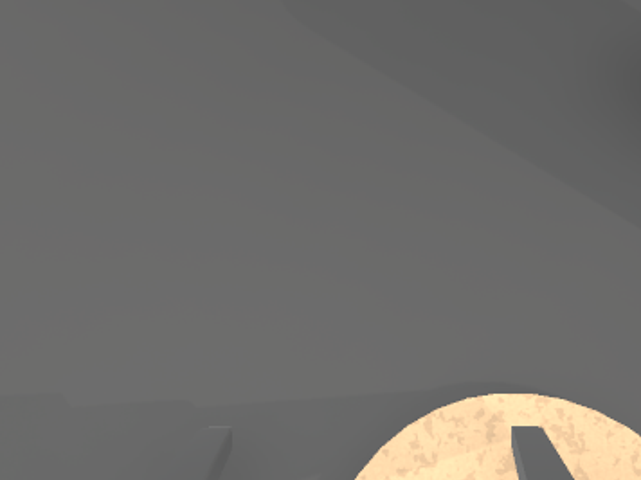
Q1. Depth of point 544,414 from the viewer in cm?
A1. ~14.4 centimeters

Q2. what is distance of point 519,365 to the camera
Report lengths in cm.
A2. ~15.6 centimeters

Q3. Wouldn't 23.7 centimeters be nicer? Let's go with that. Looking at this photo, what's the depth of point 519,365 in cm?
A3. ~15.6 centimeters

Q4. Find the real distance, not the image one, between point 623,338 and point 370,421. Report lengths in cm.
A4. ~6.9 centimeters

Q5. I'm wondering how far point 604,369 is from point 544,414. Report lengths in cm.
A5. ~2.3 centimeters

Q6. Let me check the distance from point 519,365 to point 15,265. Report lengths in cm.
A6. ~13.7 centimeters

